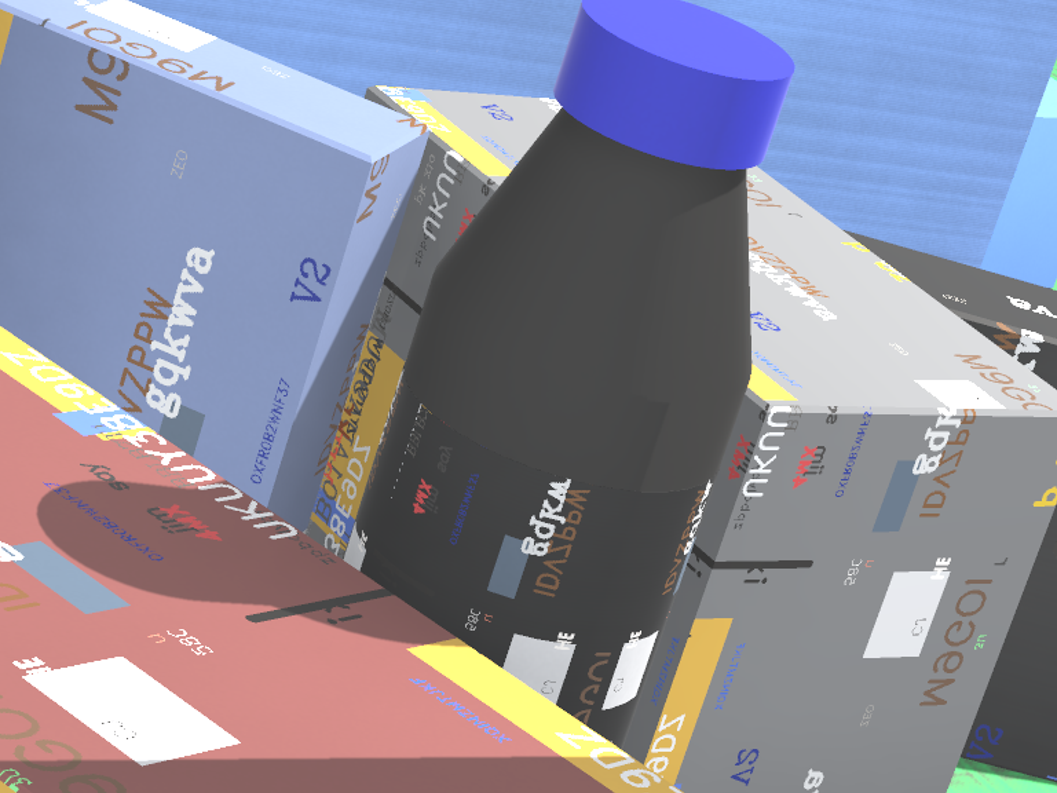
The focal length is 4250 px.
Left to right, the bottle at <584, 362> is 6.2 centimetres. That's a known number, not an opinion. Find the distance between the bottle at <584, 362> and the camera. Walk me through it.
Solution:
Real size = 6.2 cm (your figure)
Endpoints: (426, 298), (740, 405)
Size in the image = sqrt((740 - 426)^2 + (405 - 298)^2) = 332 px
Distance from the camera = focal length * real size / size in the image = 4250 * 6.2 / 332 = 79.4 cm
